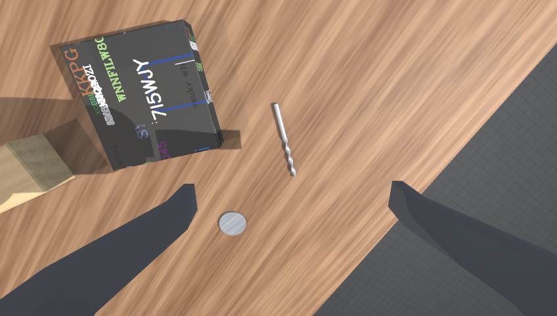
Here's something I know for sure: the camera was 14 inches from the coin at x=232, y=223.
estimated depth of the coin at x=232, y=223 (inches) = 14
